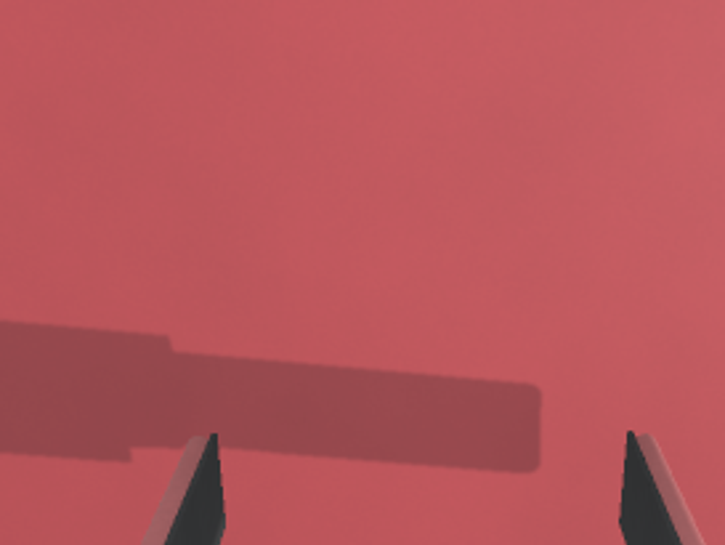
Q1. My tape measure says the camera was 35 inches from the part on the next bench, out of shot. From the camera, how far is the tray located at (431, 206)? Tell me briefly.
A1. Its depth is about 4.8 inches.

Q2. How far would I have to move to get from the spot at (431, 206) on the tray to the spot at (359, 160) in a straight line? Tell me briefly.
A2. Close to 0.5 inches.

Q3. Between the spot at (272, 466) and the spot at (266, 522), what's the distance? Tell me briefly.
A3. My estimate is 0.4 inches.

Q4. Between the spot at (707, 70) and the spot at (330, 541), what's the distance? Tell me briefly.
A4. I get 3.9 inches.

